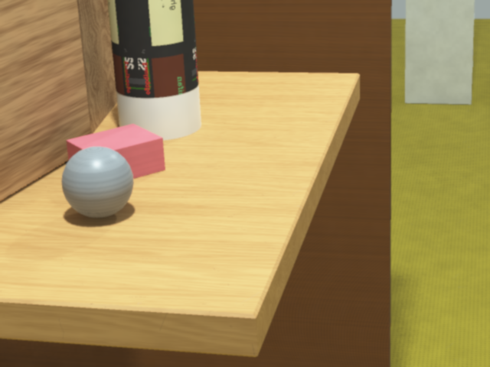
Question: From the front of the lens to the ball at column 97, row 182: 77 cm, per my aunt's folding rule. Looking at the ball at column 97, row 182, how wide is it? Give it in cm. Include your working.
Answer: Depth = 77.0 cm (given)
Opposite edges: (63, 193), (131, 170)
Apparent size = √((131 − 63)² + (193 − 170)²) = 72 px
Focal length ≈ 1050 px
Real size = depth × apparent size ÷ focal length = 77.0 × 72 ÷ 1050 = 5.3 cm
